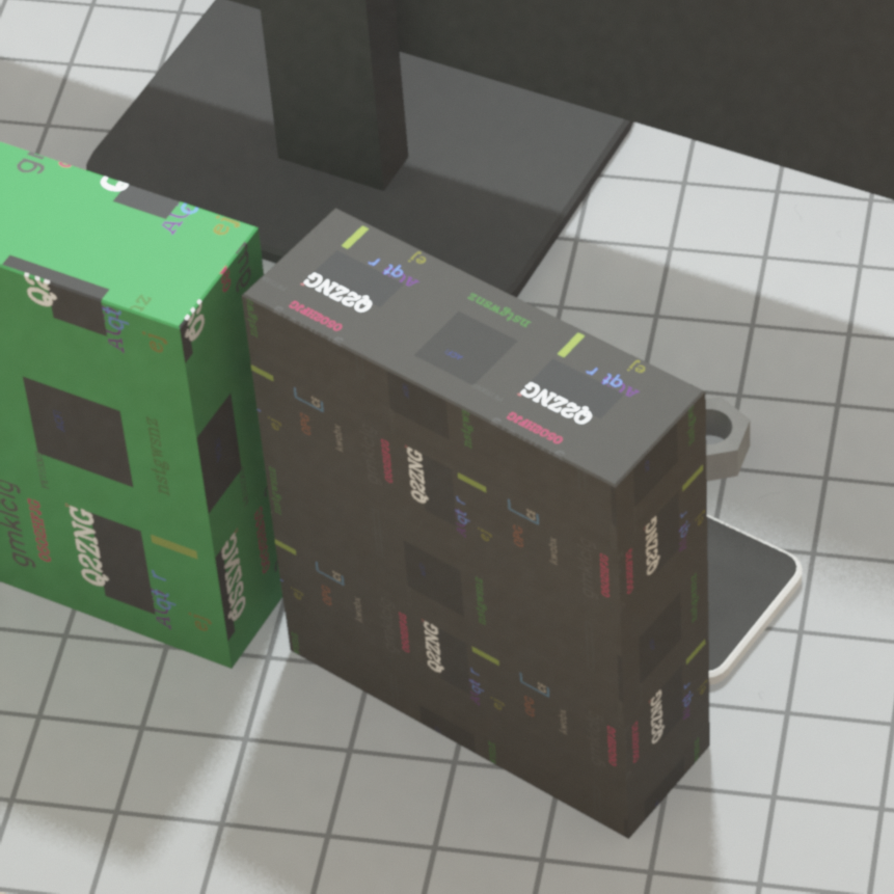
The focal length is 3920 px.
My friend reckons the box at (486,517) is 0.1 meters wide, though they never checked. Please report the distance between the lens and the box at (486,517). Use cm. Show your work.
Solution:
Real size ≈ 20.1 cm
Opposite edges: (255, 385), (708, 638)
Size in pixels = sqrt((708 - 255)^2 + (638 - 385)^2) = 519 px
Distance = focal length * real size / size in pixels = 3920 * 20.1 / 519 = 151.8 cm
